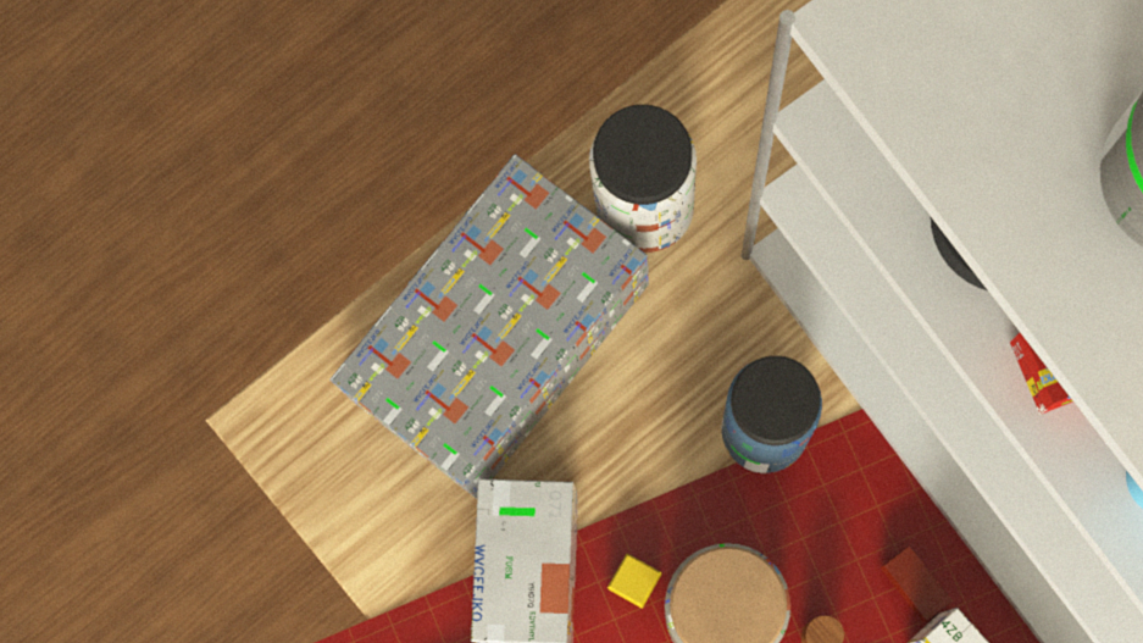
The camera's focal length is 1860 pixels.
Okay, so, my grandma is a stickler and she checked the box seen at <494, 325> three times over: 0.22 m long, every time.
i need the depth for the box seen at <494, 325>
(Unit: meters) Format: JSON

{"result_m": 1.38}

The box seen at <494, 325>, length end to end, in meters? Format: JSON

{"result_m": 0.22}

